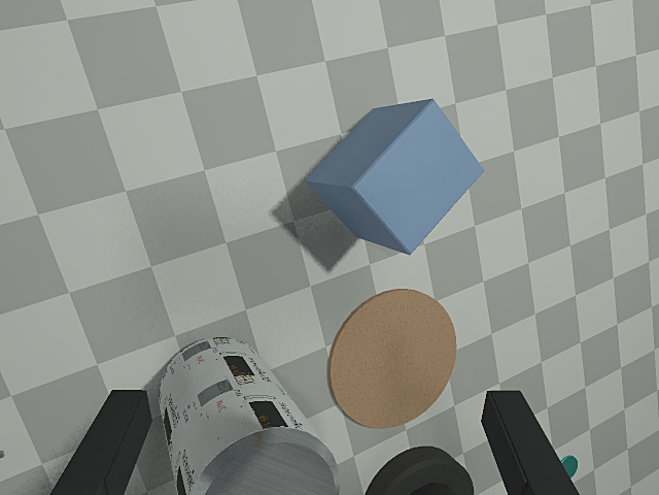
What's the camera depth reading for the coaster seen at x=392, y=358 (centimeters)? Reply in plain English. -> About 36.3 centimetres.
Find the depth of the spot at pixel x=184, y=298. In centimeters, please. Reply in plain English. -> Roughly 30.3 centimetres from the viewpoint.
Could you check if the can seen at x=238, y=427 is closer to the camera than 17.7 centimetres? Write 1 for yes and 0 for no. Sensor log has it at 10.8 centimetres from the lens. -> 1
